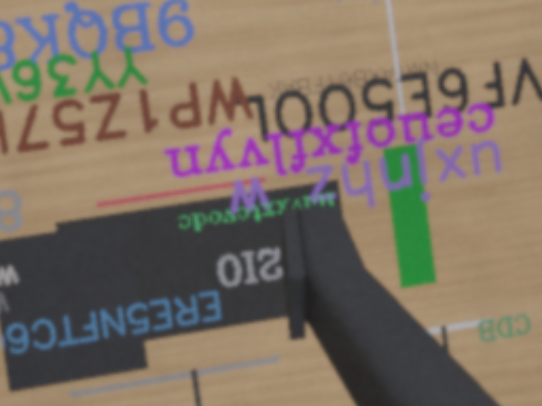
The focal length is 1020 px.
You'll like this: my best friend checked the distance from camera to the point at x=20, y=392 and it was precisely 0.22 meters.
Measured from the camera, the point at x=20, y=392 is 0.22 meters away.
